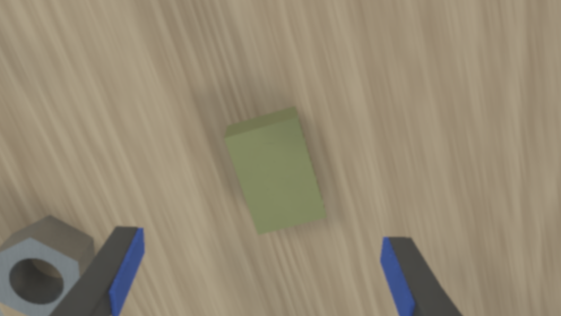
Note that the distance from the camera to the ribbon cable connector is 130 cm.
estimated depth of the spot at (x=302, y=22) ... 19.8 cm
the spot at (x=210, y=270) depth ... 24 cm
